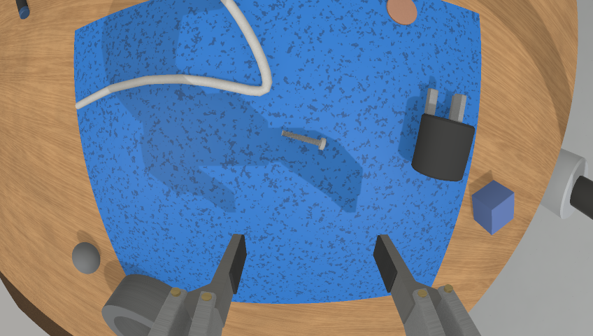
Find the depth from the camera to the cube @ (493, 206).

143 mm

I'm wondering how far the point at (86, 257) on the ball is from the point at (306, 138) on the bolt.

242 mm

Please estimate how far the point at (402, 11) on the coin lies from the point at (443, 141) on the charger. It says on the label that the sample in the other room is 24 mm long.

88 mm

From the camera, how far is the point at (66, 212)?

170 mm

